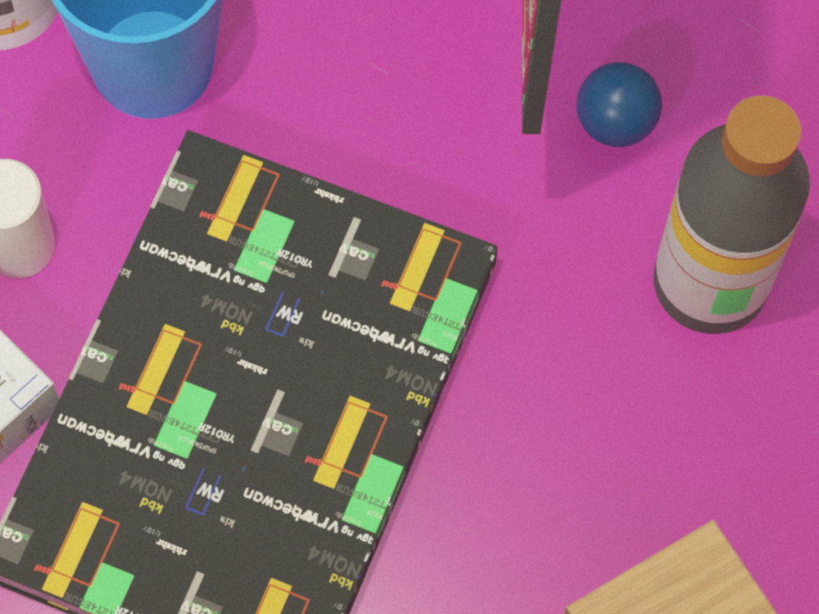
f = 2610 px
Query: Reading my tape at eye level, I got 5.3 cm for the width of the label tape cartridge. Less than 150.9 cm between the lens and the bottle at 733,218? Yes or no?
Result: Yes
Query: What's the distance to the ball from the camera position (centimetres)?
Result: Approximately 119.5 cm
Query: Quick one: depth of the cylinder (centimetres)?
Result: Approximately 115 cm
